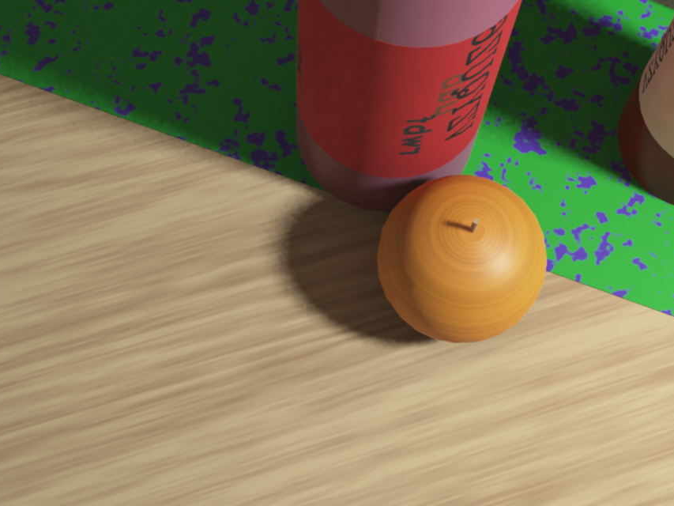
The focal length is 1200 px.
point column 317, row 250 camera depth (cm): 57.1
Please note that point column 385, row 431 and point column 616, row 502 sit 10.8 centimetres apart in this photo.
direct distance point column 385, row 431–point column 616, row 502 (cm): 10.8
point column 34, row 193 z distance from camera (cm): 57.7
